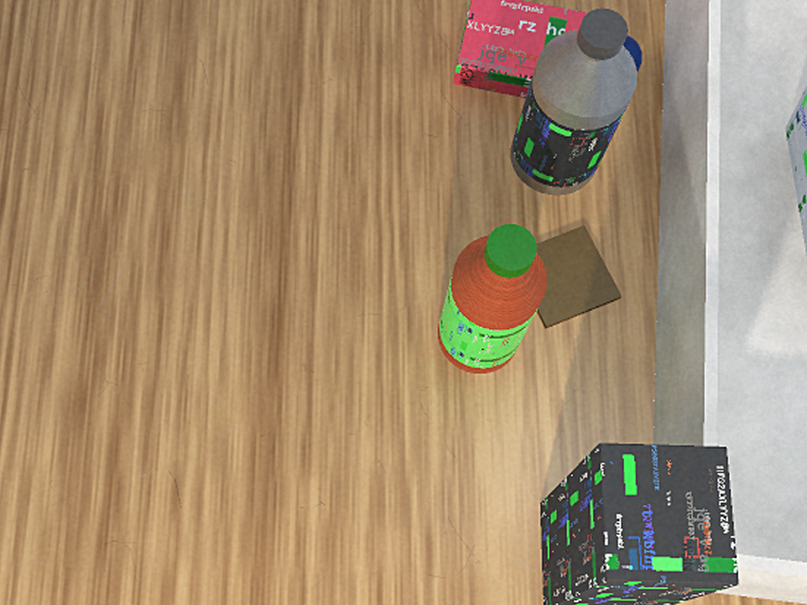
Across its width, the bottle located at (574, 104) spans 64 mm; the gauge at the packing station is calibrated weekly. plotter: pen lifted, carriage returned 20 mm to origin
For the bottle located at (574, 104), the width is 64 mm.
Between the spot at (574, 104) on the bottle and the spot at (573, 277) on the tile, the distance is 147 mm.
